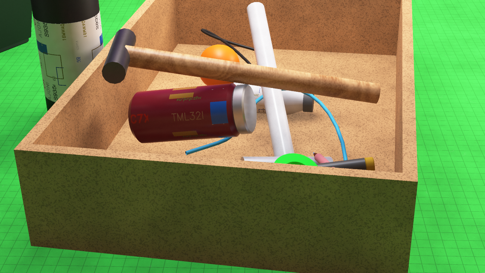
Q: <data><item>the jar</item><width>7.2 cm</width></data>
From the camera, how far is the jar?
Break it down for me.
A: True size = 7.2 cm (as stated)
Opposite edges: (190, 86), (194, 139)
Apparent size = √((194 − 190)² + (139 − 86)²) = 53 px
Focal length ≈ 780 px
Distance = focal length × true size ÷ apparent size = 780 × 7.2 ÷ 53 = 106.0 cm
